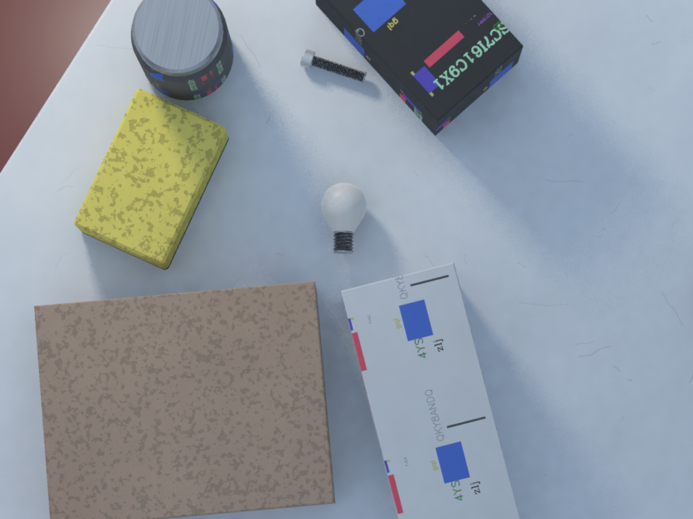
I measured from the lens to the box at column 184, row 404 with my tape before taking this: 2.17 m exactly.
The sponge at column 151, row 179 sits 2.21 m from the camera.
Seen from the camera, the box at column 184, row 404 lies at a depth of 2.17 m.
